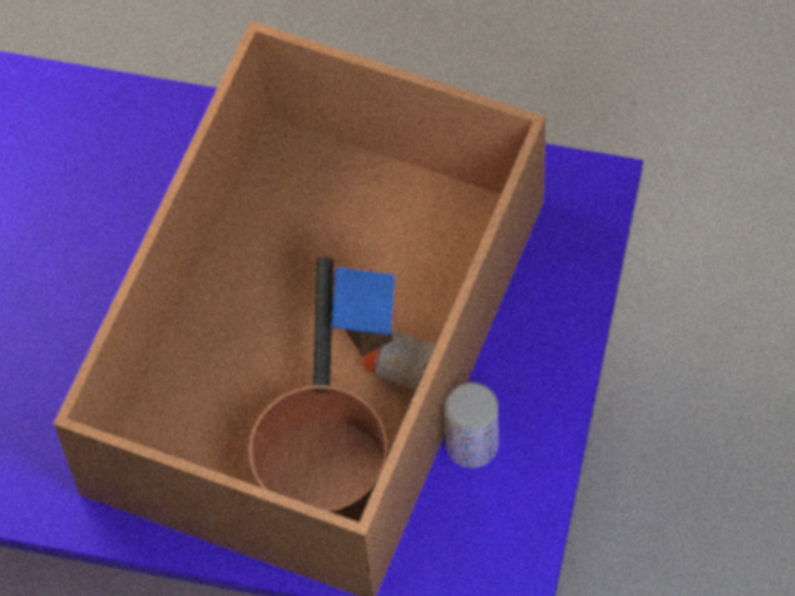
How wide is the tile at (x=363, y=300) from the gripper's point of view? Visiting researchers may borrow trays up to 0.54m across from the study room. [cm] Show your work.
Depth ≈ 348.1 cm
Endpoints: (333, 298), (392, 303)
Size in pixels = √((392 − 333)² + (303 − 298)²) = 59 px
Focal length ≈ 2800 px
True size = depth × size in pixels ÷ focal length = 348.1 × 59 ÷ 2800 = 7.3 cm
